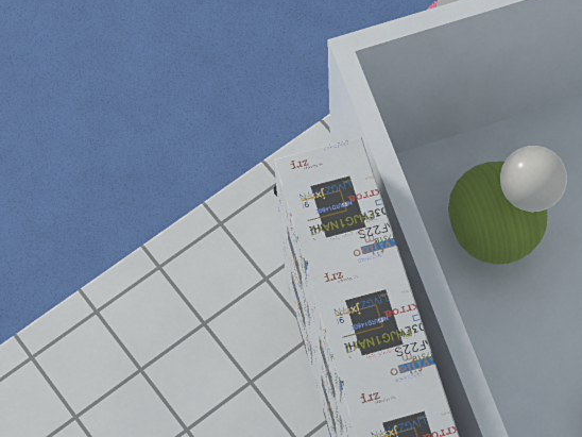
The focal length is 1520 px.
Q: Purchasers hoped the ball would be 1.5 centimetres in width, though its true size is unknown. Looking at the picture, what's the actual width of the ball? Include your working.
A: Distance: about 98.3 cm
Edge pixels: (500, 178), (566, 178)
Span in pixels = 566 - 500 = 66 px
Physical span = distance * span in pixels / focal length = 98.3 * 66 / 1520 = 4.3 cm
